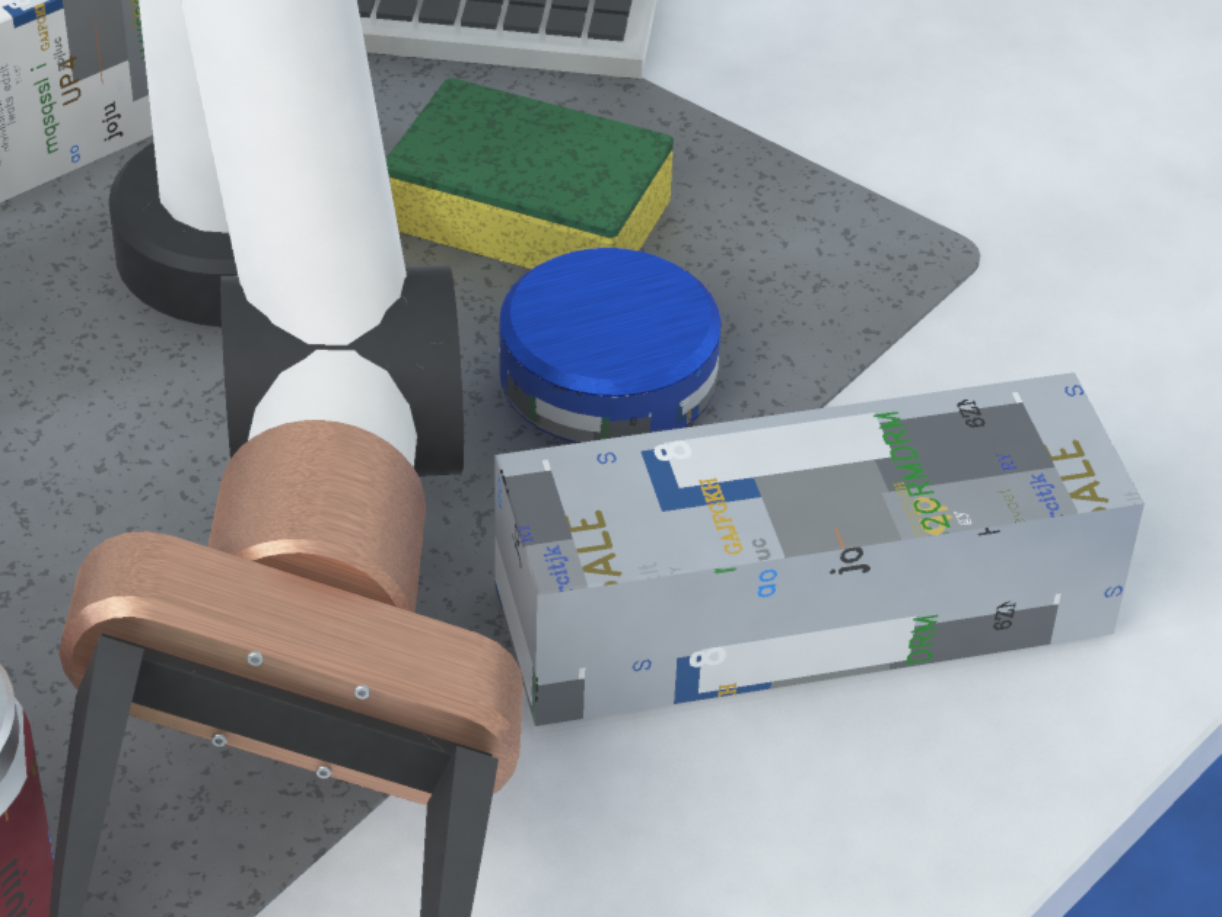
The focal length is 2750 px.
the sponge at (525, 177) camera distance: 43.9 inches
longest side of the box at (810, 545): 8.8 inches
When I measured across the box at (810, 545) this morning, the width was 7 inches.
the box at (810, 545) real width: 7 inches
